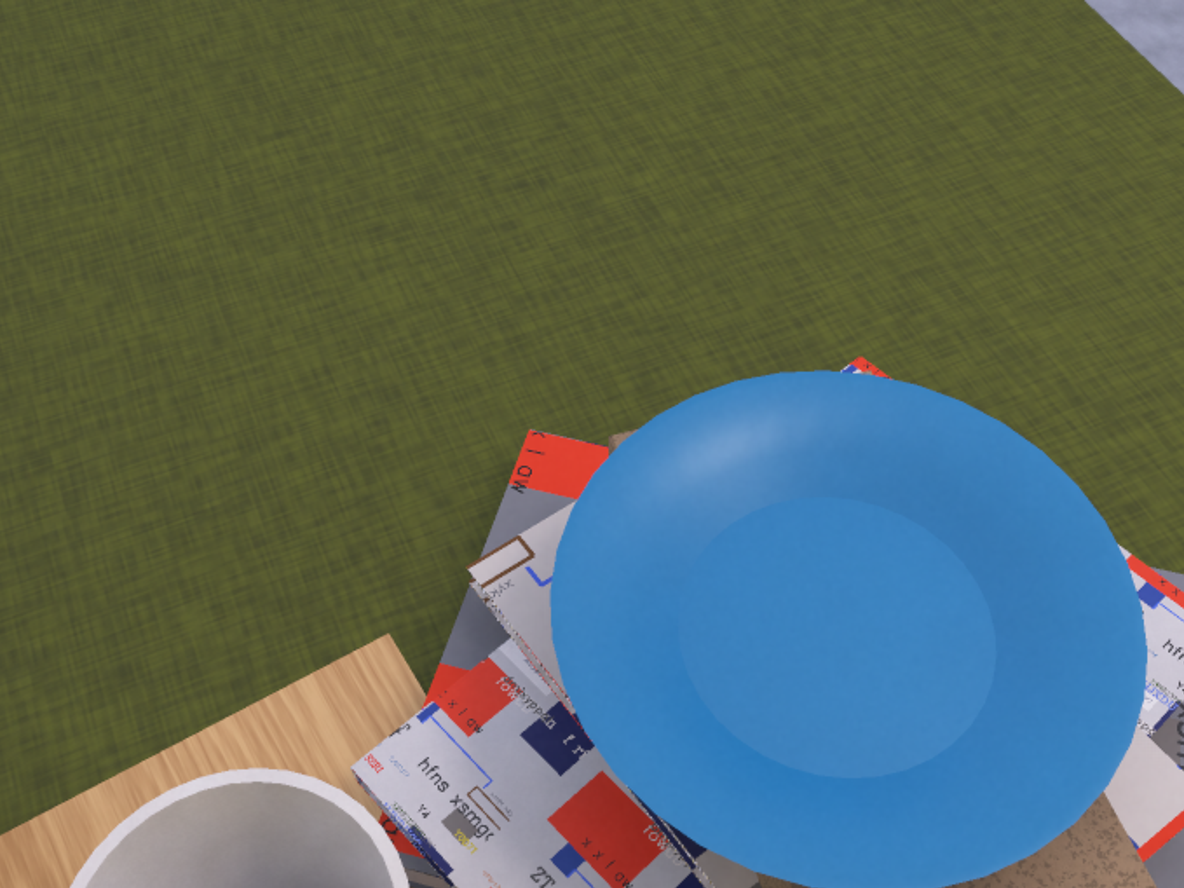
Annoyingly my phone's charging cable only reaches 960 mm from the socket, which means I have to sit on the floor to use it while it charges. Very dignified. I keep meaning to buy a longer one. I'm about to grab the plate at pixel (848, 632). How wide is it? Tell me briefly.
That'd be about 140 mm.
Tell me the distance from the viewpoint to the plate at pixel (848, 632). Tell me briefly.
Somewhere near 316 mm.
